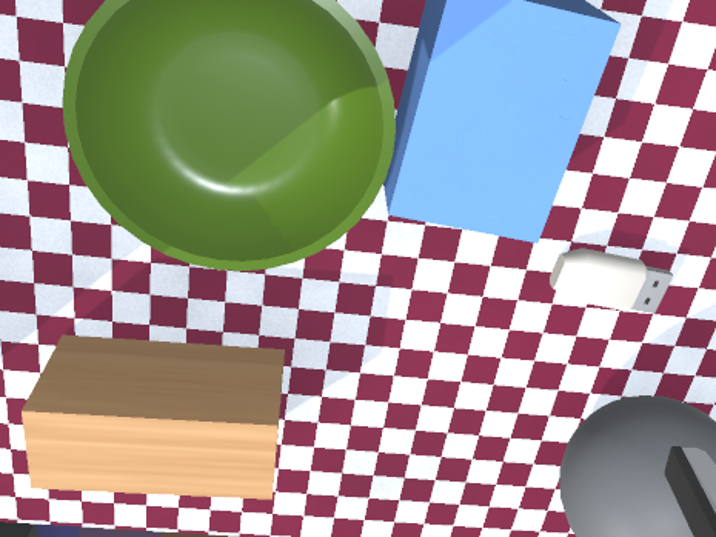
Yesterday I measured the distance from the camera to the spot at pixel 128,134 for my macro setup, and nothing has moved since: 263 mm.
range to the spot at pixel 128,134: 263 mm
